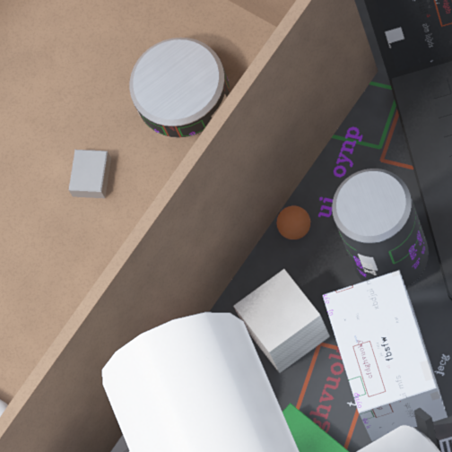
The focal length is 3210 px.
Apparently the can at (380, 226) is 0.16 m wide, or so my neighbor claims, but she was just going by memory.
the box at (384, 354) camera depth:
2.65 m
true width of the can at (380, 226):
0.06 m
